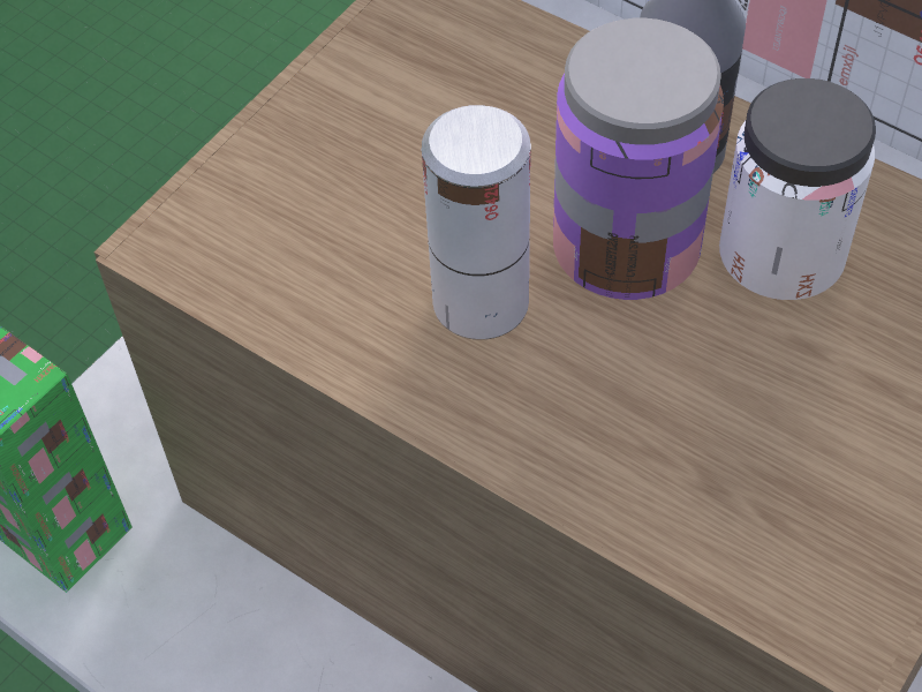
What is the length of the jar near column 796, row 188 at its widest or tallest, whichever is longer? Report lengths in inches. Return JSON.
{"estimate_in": 4.8}
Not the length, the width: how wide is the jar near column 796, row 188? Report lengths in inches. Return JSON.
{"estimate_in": 2.7}
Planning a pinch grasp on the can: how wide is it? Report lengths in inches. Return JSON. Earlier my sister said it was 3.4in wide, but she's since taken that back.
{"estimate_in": 2}
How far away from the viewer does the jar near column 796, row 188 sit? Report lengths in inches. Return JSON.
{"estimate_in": 30.5}
